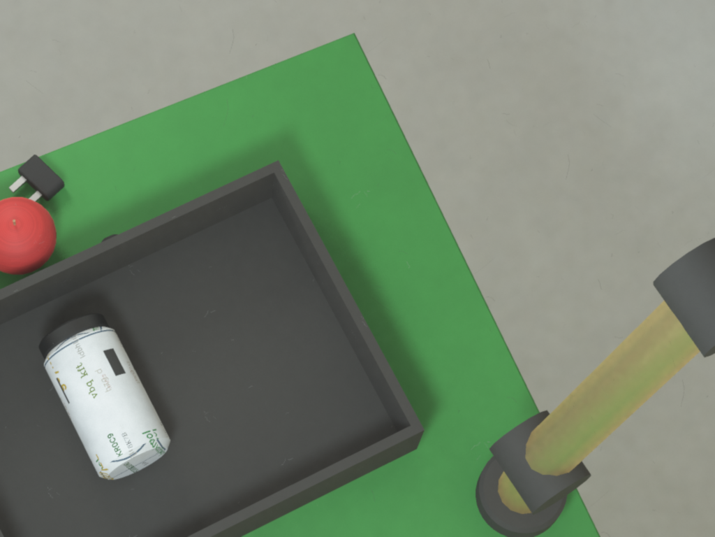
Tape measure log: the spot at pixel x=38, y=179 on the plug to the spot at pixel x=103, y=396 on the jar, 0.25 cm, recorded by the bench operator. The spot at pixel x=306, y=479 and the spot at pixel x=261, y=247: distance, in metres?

0.26 m

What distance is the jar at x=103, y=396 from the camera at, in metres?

2.12 m

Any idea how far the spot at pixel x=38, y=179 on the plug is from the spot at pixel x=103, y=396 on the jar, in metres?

About 0.25 m, going by the photo. Is 0.25 cm a typo?

